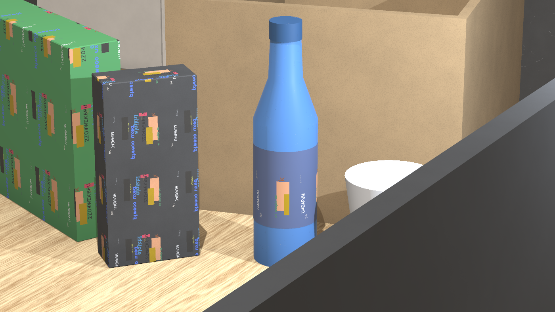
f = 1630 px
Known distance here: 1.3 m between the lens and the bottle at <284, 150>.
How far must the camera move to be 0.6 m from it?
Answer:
Going by the figure you gave, it's 0.7 m.
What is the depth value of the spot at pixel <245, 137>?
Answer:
The camera sees the spot at pixel <245, 137> at a depth of 1.43 m.
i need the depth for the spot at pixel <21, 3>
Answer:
The spot at pixel <21, 3> sits 1.48 m from the camera.
